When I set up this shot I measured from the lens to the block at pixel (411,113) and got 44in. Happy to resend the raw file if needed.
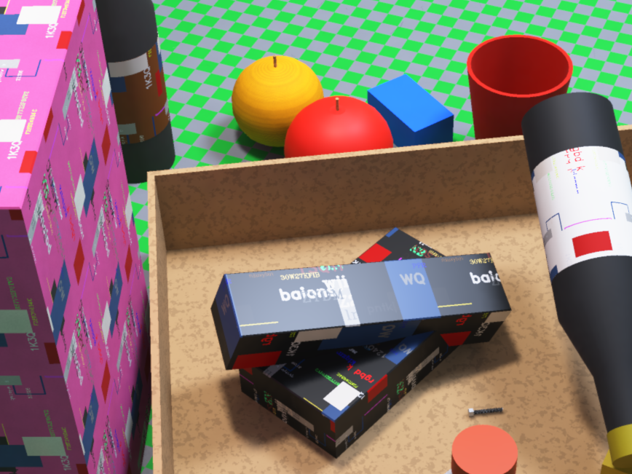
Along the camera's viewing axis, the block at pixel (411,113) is 44in out.
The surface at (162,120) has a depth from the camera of 43in.
